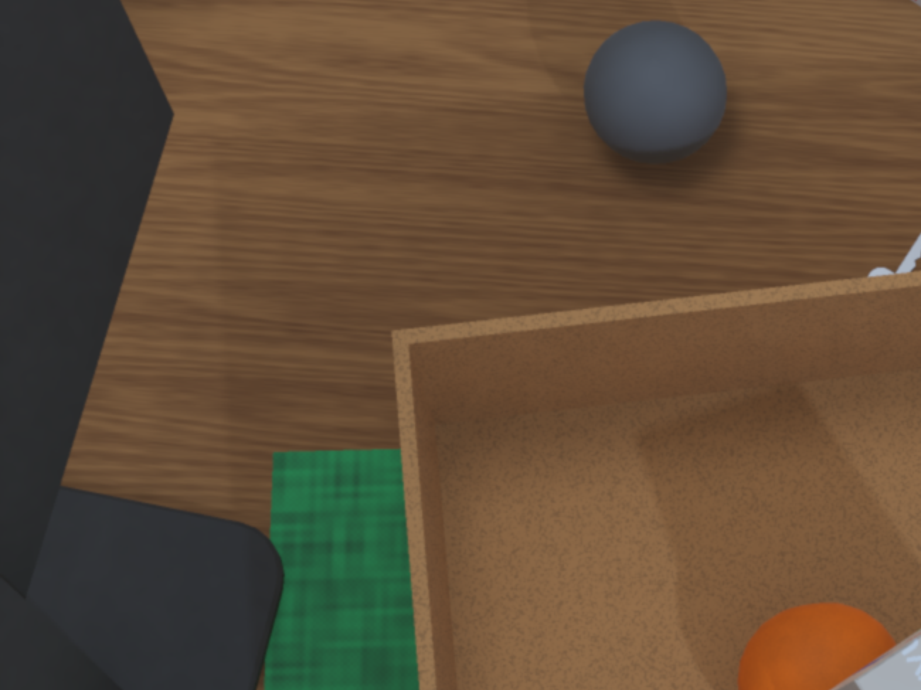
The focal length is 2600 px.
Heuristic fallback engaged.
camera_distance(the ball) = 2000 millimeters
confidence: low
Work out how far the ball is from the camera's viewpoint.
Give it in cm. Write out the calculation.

Real span: about 6.5 cm
Edge pixels: (584, 92), (726, 92)
Apparent span = 726 - 584 = 142 px
Distance = focal length * real span / apparent span = 2600 * 6.5 / 142 = 119.0 cm
